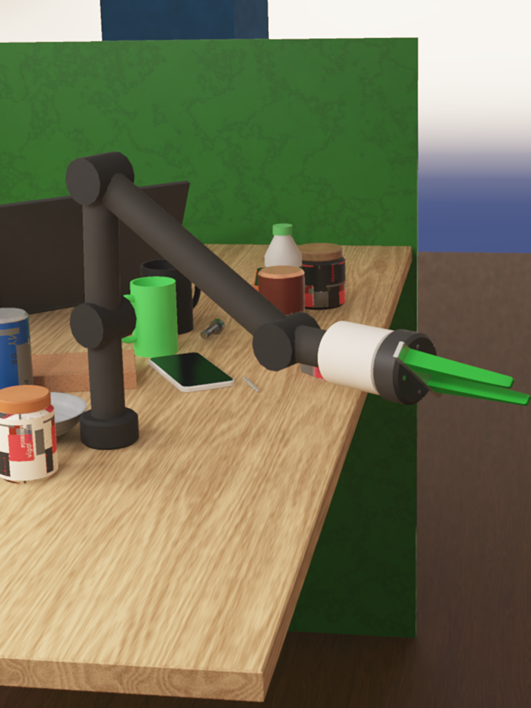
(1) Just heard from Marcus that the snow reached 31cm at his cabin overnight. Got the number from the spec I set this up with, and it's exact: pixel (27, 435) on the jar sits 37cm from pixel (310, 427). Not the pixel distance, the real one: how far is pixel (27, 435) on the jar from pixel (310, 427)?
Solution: According to the information above, 37cm.
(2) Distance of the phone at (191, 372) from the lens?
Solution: It's 205cm away.
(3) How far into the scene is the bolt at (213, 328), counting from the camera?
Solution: It's 225cm away.
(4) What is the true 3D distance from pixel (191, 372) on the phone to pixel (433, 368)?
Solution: I get 63cm.
